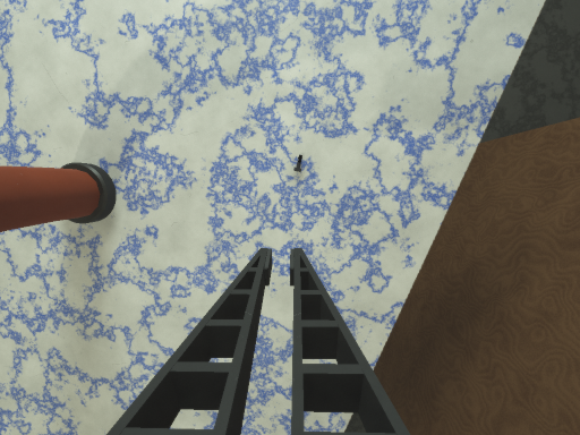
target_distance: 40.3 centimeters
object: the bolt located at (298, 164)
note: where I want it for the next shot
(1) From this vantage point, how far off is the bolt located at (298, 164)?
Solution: 35.6 centimeters
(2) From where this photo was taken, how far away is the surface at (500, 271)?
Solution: 60 centimeters
